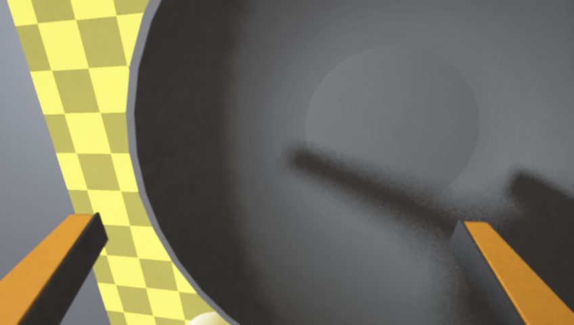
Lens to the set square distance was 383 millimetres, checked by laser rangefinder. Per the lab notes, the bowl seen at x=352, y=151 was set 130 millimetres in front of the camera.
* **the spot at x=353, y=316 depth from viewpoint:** 129 millimetres
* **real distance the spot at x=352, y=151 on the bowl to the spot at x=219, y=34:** 61 millimetres
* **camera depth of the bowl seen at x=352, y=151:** 130 millimetres
